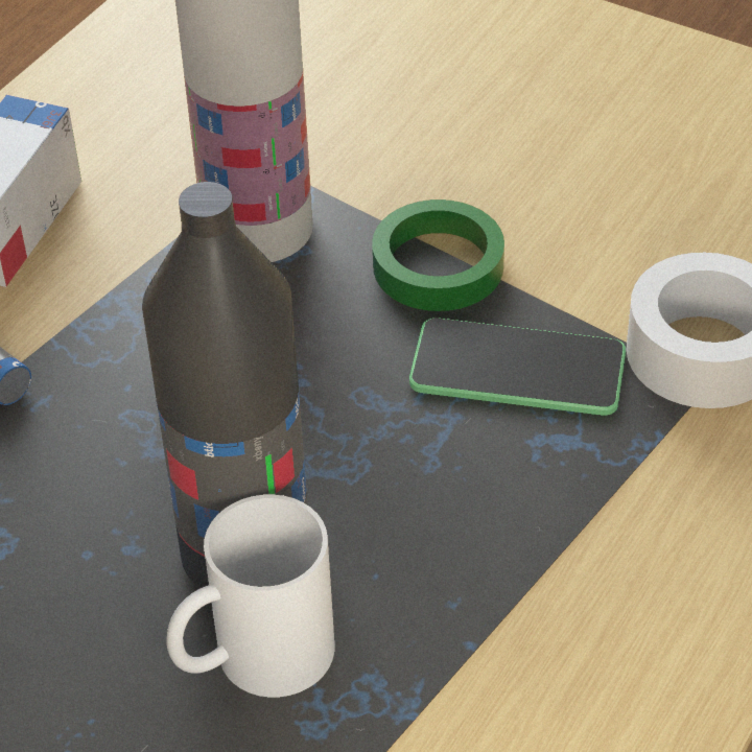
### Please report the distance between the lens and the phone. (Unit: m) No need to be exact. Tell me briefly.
Depth: 1.4 m.

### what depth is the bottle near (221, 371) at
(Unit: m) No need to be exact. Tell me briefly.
1.1 m.

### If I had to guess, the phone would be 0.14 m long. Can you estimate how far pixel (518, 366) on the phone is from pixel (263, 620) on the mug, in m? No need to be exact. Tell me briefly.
About 0.34 m, straight-line.

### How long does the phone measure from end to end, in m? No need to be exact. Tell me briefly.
Looks like 0.15 m.

